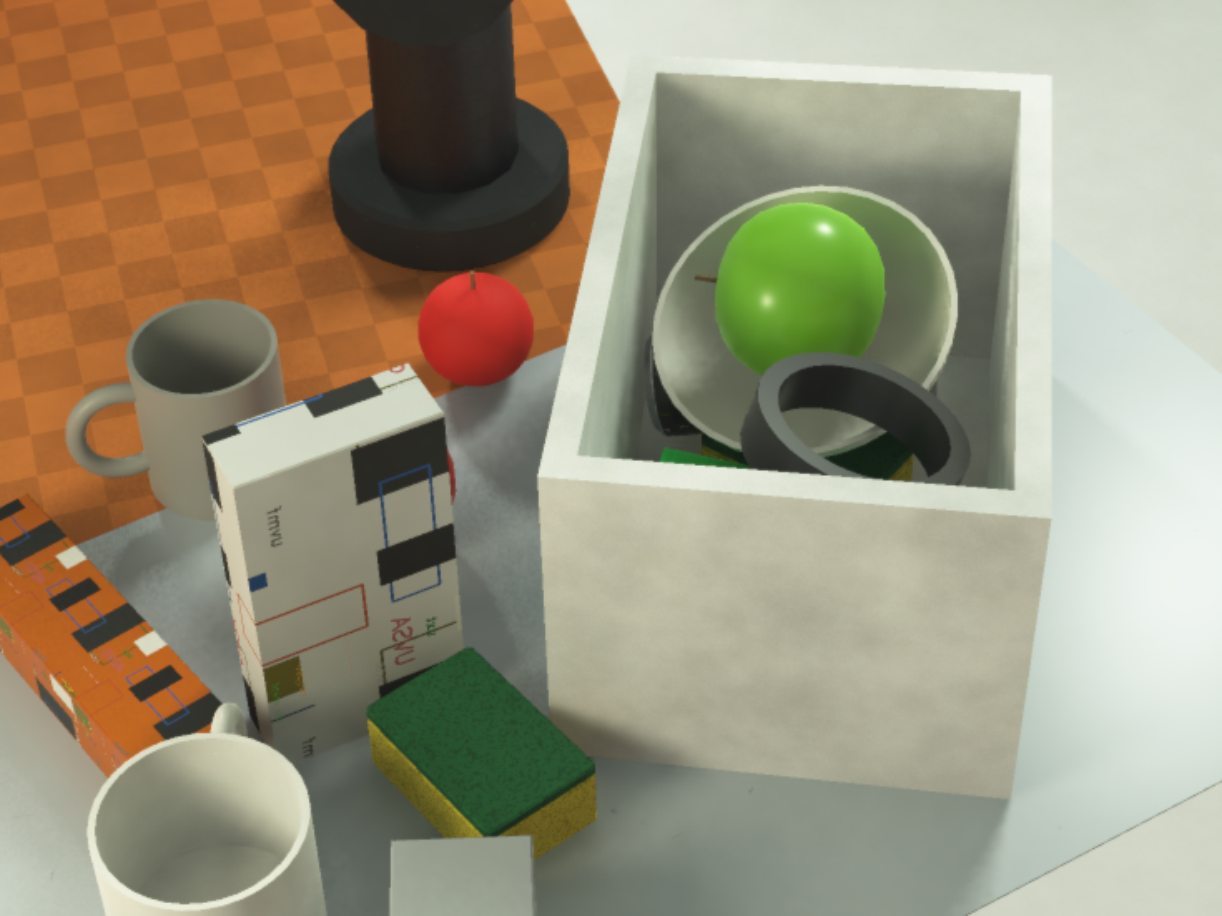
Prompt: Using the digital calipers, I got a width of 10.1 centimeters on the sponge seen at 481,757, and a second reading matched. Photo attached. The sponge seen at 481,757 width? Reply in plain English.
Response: In reality, the sponge seen at 481,757 is 10.1 centimeters wide.

